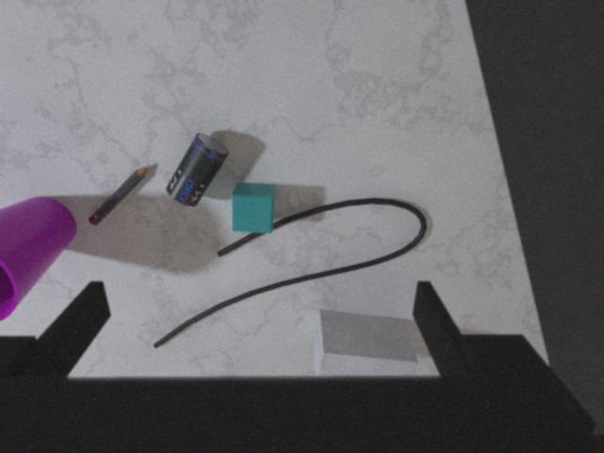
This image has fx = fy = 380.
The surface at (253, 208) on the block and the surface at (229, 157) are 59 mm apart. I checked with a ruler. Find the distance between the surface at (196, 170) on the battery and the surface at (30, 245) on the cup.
150 mm.
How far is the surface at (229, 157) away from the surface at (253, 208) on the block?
59 mm.
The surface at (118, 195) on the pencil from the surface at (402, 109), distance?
285 mm.
